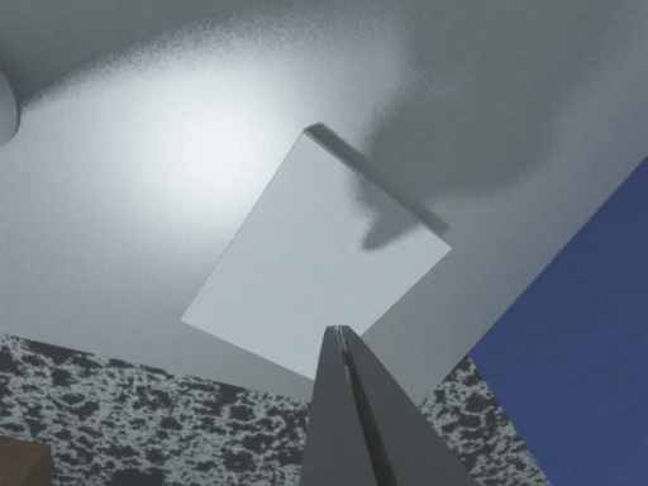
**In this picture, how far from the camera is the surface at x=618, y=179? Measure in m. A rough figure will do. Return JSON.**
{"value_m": 0.24}

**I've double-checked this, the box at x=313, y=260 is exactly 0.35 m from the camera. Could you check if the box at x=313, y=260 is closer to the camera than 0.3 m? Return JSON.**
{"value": false}

